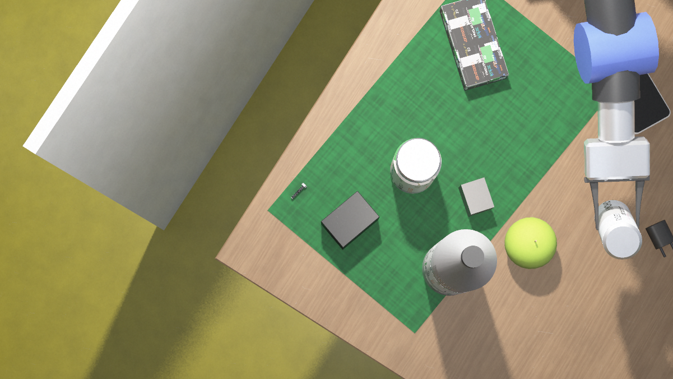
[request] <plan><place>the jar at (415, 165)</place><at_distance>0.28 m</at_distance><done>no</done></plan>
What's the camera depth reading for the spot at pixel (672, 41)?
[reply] The spot at pixel (672, 41) is at a depth of 1.89 m.
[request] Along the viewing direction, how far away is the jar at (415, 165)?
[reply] The jar at (415, 165) has a depth from the camera of 1.73 m.
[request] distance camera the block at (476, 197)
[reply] In camera coordinates, the block at (476, 197) has a depth of 1.81 m.
